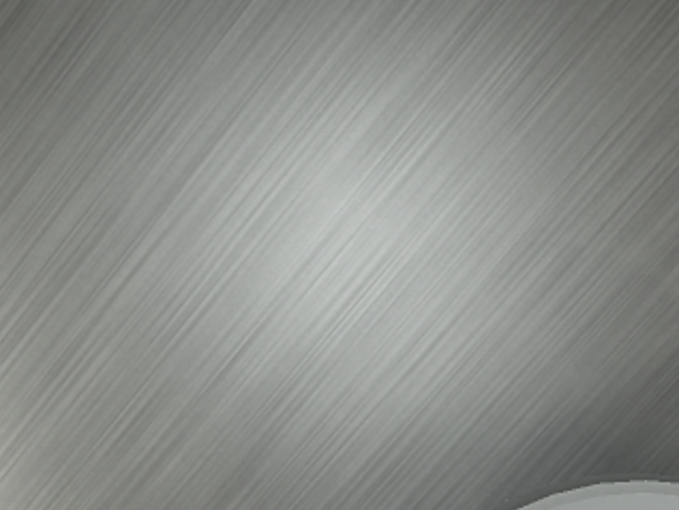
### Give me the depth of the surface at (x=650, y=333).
26 centimetres

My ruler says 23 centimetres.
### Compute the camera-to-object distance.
23 centimetres

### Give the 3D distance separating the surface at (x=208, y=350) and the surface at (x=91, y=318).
2.9 centimetres

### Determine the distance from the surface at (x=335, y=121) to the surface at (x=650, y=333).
8.8 centimetres

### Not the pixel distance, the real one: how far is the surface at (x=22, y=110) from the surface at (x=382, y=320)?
9.6 centimetres

